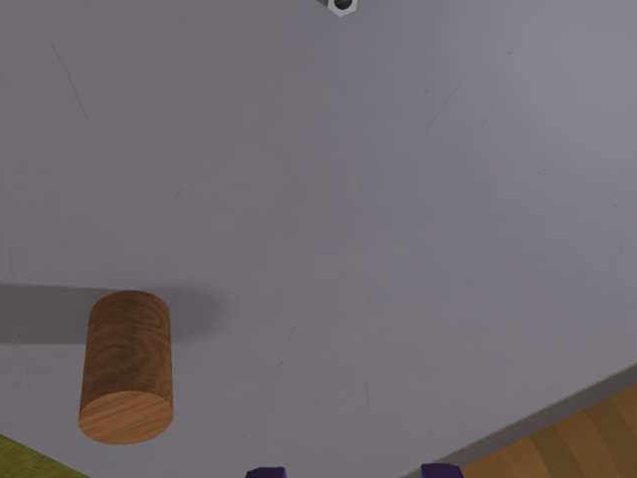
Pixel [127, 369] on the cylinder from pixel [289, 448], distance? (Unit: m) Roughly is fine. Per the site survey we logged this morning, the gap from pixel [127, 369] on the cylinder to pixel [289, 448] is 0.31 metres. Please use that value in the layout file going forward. 0.31 metres, going by the figure you gave.
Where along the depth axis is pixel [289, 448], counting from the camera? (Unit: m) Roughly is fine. 0.67 metres from the camera.
